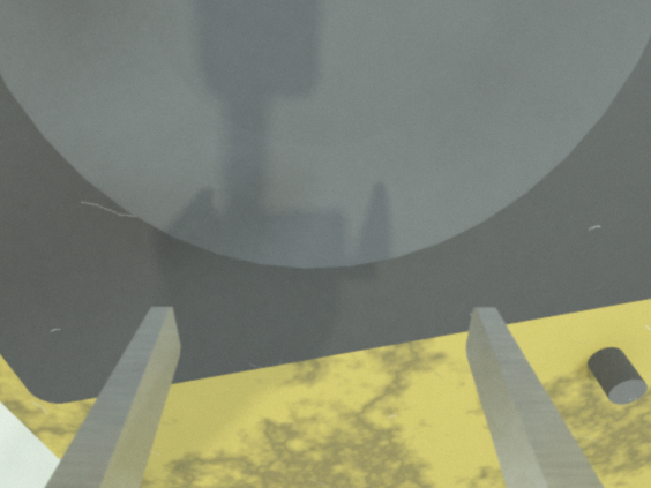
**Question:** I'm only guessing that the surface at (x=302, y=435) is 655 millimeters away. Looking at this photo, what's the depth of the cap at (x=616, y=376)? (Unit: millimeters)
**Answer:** 287 millimeters

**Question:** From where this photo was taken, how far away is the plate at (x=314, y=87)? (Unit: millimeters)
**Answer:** 200 millimeters

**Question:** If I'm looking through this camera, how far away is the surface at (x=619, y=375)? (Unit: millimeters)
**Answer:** 287 millimeters

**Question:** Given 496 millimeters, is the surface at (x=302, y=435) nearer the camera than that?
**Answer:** yep

